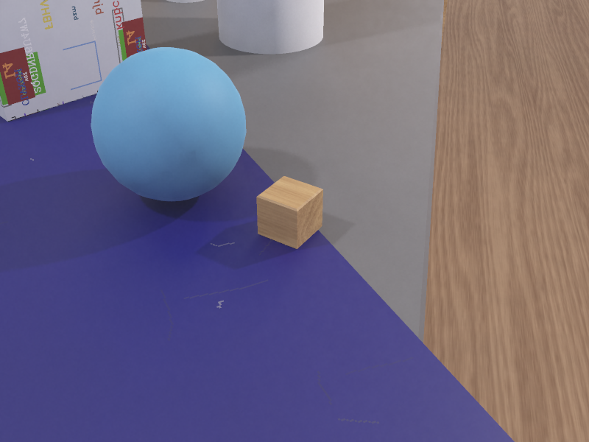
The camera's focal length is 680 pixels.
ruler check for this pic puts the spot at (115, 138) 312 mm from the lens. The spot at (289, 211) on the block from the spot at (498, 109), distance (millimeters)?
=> 2142 mm
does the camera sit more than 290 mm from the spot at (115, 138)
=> Yes
